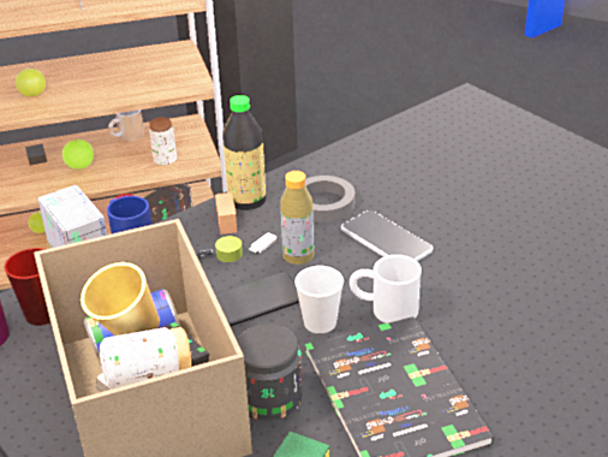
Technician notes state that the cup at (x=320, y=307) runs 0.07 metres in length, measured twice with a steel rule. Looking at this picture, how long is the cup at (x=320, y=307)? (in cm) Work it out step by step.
Physical size = 7.0 cm (from the question)
So the length is 7.0 cm.
